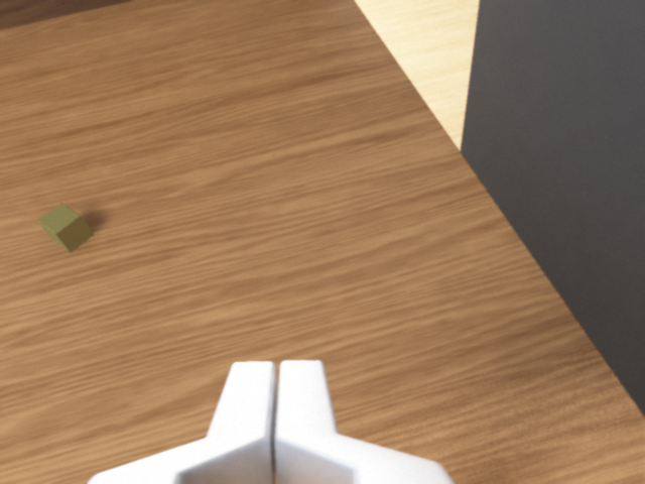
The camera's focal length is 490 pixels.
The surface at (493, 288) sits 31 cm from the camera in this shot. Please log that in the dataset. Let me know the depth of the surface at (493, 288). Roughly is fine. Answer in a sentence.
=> The depth is 31 cm.
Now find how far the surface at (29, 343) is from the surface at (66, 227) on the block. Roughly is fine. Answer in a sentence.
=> I get 8 cm.
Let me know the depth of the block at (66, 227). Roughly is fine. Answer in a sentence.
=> The depth is 36 cm.
